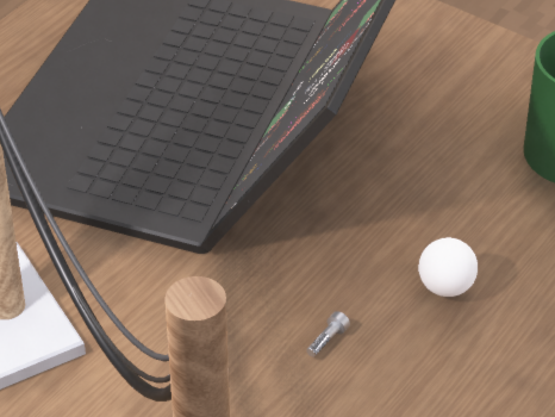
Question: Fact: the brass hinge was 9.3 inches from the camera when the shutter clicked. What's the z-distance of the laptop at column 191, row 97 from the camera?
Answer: 56 inches.

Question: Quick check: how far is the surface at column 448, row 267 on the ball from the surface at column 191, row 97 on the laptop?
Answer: 11.5 inches.

